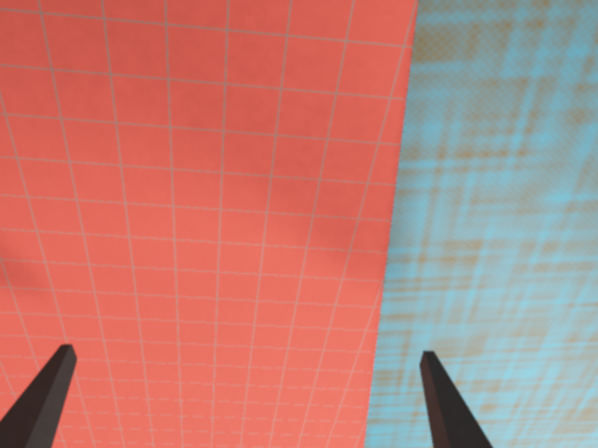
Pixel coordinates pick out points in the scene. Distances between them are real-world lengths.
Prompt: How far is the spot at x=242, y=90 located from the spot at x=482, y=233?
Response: Close to 0.06m.

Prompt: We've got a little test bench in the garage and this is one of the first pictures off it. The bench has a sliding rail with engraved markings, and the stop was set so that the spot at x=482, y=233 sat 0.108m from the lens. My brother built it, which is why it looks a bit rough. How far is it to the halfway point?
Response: That comes to 0.054m.

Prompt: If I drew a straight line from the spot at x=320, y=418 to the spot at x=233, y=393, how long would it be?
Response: 0.028m

